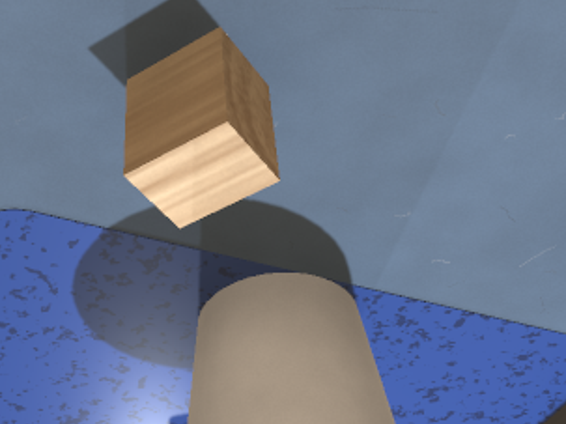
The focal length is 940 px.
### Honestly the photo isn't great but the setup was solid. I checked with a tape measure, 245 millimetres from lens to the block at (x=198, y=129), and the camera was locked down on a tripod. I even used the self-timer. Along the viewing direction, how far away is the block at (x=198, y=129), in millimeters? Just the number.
245

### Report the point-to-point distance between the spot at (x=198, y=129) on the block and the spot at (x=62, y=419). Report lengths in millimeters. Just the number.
221

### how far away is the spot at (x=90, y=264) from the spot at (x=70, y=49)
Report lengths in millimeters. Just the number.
97

